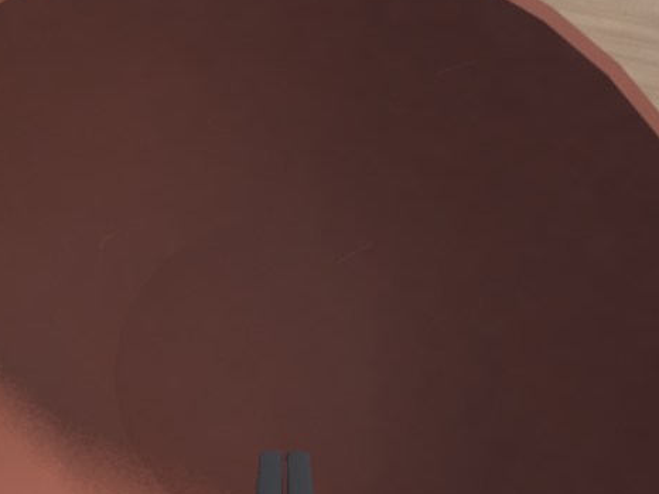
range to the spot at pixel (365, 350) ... 19.9cm
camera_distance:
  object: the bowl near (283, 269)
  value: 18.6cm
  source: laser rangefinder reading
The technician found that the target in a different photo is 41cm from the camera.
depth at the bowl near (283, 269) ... 18.6cm
